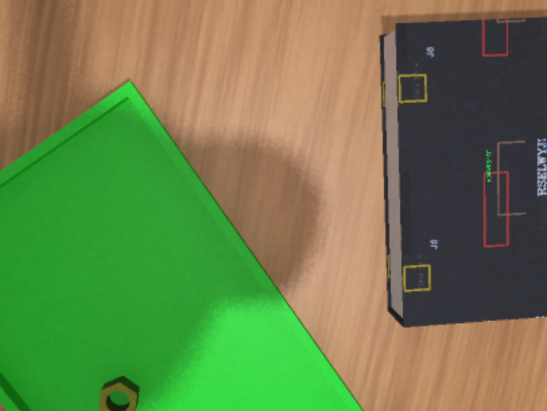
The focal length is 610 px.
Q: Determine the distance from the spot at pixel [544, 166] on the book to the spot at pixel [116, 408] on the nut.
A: About 259 mm
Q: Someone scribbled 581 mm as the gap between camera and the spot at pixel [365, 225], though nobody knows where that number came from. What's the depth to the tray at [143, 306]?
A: About 332 mm
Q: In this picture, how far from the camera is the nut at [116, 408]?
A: About 331 mm
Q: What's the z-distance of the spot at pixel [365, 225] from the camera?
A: About 339 mm
